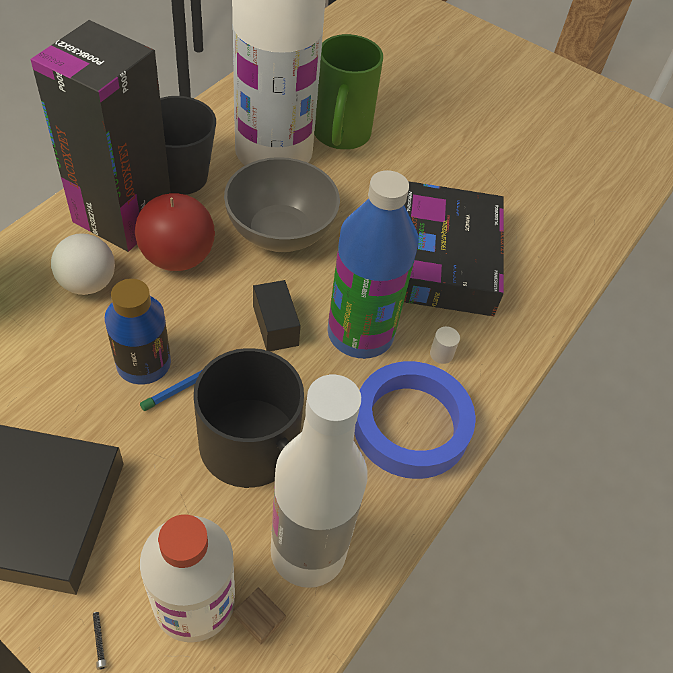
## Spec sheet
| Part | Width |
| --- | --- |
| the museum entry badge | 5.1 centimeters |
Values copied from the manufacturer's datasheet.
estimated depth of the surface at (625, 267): 193.1 centimeters
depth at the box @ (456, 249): 77.3 centimeters
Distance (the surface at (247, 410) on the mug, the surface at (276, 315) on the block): 9.1 centimeters
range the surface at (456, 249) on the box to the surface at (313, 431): 38.2 centimeters
